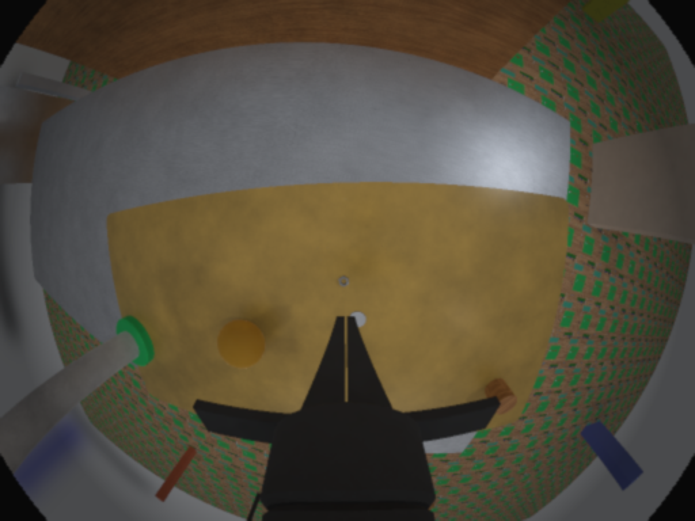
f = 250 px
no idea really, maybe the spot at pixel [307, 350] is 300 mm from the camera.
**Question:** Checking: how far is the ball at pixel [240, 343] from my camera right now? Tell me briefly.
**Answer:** Estimated at 225 mm.

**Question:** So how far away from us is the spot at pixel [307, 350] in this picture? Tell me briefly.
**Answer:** Roughly 275 mm.

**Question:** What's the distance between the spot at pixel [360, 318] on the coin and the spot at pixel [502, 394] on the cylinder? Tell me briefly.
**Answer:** Around 212 mm, point to point.

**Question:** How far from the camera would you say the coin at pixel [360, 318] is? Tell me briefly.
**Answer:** 260 mm.

